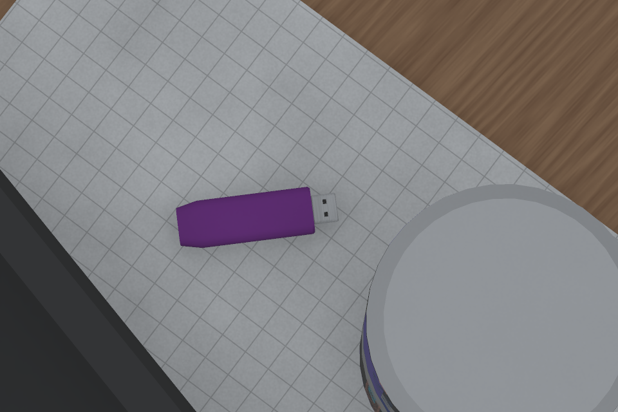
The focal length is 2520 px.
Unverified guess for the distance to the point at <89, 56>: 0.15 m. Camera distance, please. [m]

It's 0.725 m away.

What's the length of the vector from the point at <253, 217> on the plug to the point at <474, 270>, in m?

Around 0.13 m, point to point.

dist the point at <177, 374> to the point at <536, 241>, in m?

~0.155 m

